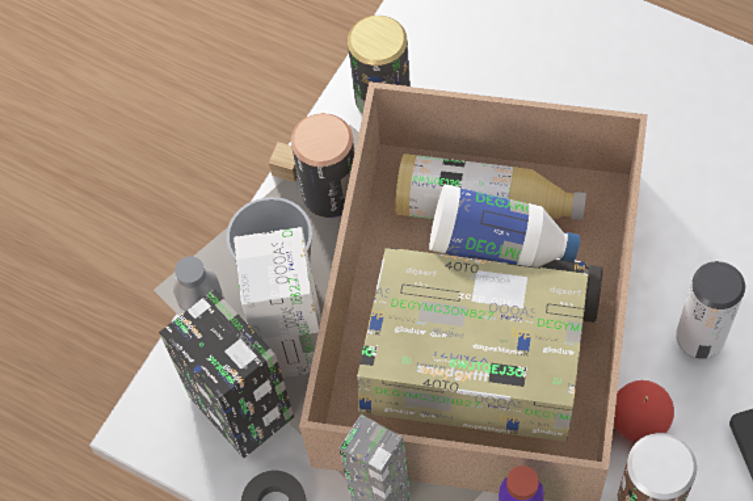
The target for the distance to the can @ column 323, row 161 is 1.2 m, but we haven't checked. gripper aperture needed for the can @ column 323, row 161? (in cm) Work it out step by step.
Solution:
Depth ~ 158.3 cm
Opposite edges: (297, 170), (352, 161)
Size in the image = sqrt((352 - 297)**2 + (170 - 161)**2) = 56 px
Focal length ~ 1490 px
True size = depth * size in the image / focal length = 158.3 * 56 / 1490 = 5.9 cm
